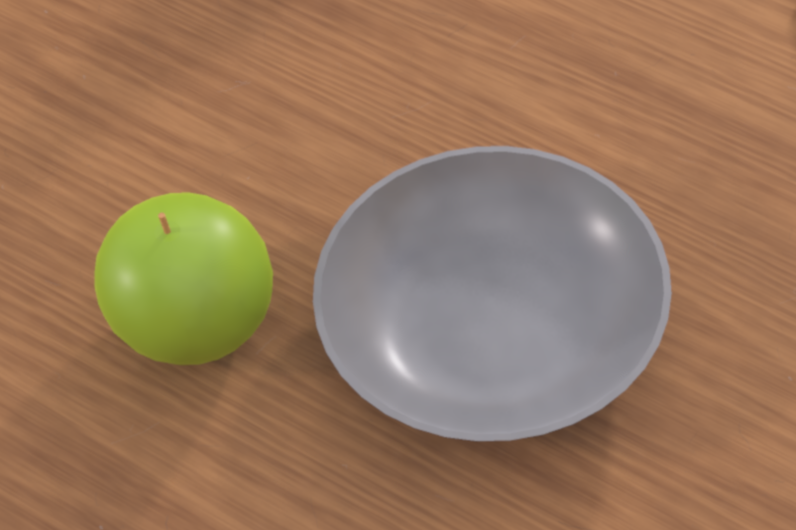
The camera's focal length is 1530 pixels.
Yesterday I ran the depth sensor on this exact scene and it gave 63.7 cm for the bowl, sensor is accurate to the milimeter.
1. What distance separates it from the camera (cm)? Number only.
63.7
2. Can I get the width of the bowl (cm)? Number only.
14.1
